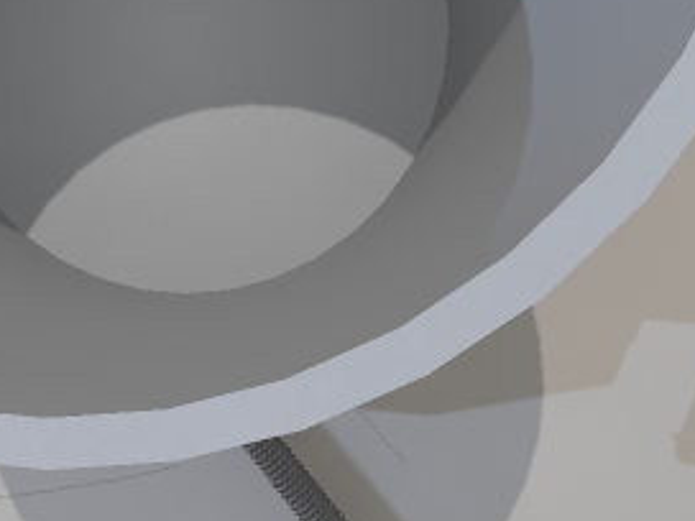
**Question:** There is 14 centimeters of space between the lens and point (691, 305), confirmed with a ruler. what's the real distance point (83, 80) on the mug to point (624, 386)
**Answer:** I get 9.5 centimeters.

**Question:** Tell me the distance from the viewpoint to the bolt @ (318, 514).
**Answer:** 12.9 centimeters.

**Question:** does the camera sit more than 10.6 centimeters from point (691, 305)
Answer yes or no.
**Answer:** Yes.

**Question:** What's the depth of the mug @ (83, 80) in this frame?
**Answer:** The camera is 12.5 centimeters from the mug @ (83, 80).

